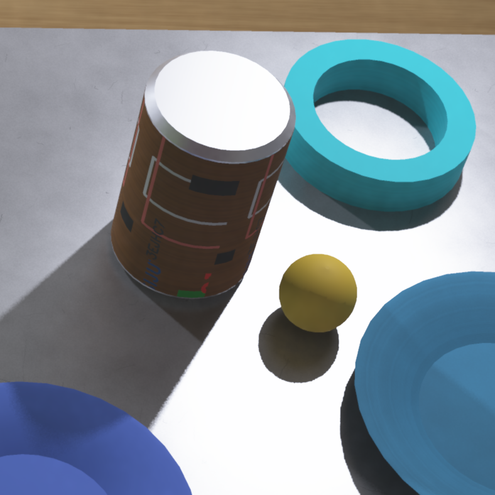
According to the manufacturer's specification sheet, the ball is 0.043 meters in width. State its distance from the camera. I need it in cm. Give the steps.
Actual span ≈ 4.3 cm (as stated)
Edge pixels: (279, 293), (357, 293)
Apparent span = 357 − 279 = 78 px
Focal length ≈ 2090 px
Distance = focal length × actual span / apparent span = 2090 × 4.3 / 78 = 115.2 cm
